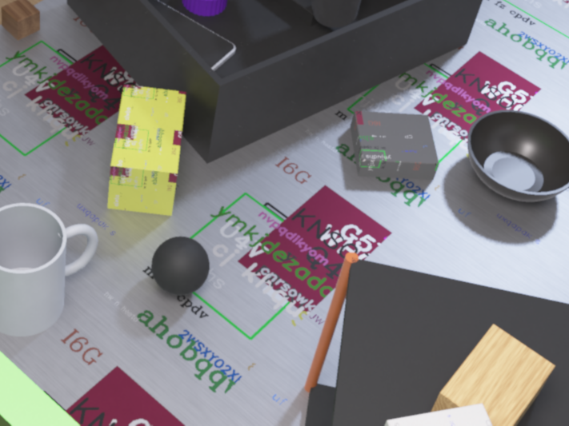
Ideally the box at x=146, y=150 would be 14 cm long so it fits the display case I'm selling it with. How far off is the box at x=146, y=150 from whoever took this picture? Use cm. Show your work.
Physical size ≈ 13.2 cm
Edge pixels: (139, 211), (153, 88)
Apparent size = √((153 − 139)² + (211 − 88)²) = 124 px
Focal length ≈ 1160 px
Depth = focal length × physical size ÷ apparent size = 1160 × 13.2 ÷ 124 = 123.5 cm
